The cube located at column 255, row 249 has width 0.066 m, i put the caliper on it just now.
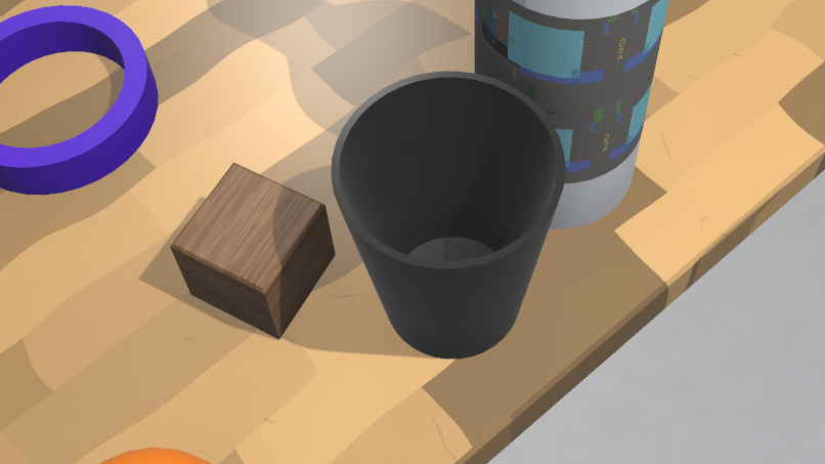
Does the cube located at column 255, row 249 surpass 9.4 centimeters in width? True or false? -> False
